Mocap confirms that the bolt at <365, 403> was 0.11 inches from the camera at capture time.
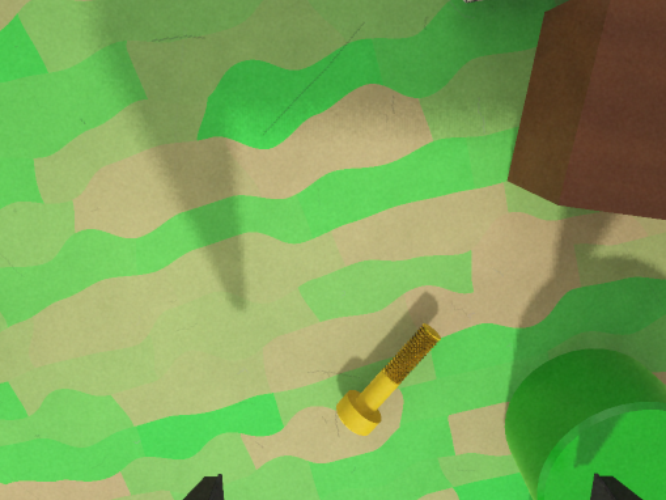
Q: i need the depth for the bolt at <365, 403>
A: About 5.2 inches, going by the photo. Is 0.11 inches a typo?
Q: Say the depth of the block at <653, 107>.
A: about 3.5 inches
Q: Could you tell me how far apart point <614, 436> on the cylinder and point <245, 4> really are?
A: about 4.8 inches
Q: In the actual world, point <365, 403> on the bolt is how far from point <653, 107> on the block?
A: about 3.5 inches
